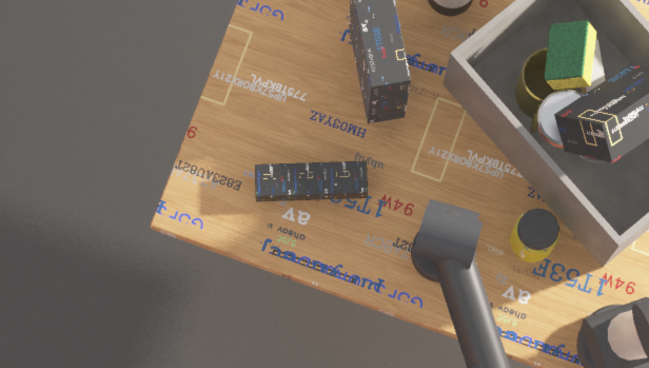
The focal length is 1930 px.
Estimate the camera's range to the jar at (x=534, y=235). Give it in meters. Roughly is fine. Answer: approximately 2.9 metres
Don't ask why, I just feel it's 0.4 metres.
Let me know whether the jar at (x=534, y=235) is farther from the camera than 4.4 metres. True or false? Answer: false
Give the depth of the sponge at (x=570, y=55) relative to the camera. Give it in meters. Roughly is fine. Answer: approximately 2.9 metres
